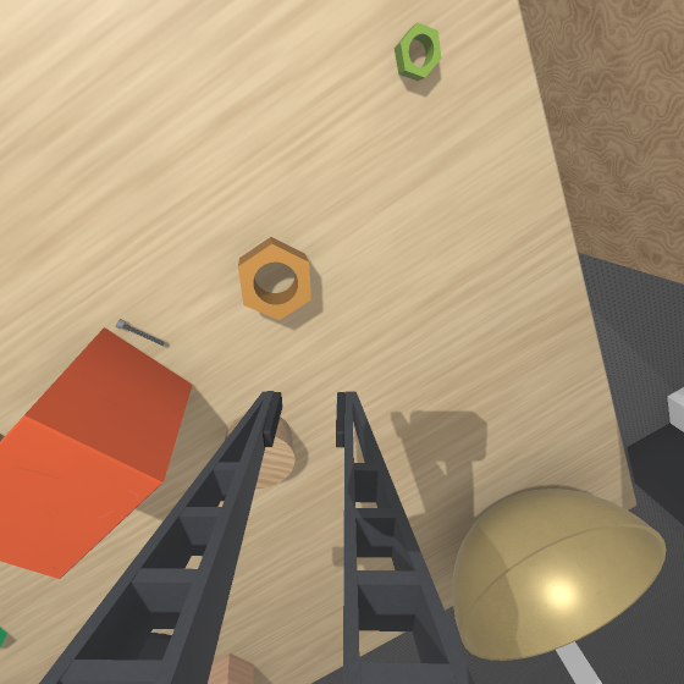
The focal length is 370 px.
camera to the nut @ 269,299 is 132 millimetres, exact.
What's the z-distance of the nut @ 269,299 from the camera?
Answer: 132 millimetres
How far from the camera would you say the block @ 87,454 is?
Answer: about 95 millimetres
